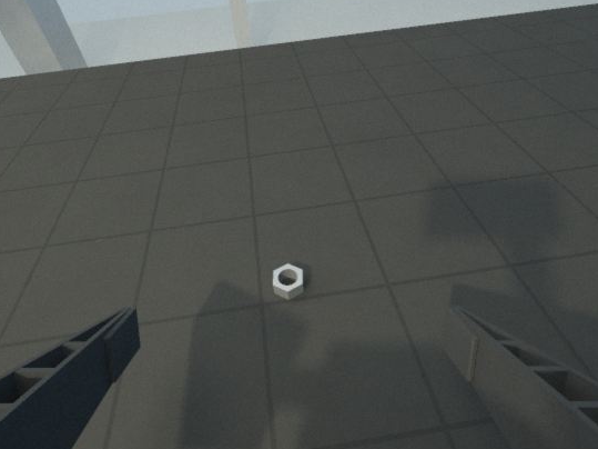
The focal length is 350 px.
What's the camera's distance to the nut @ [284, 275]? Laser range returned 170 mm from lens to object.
170 mm
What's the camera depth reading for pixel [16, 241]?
201 mm
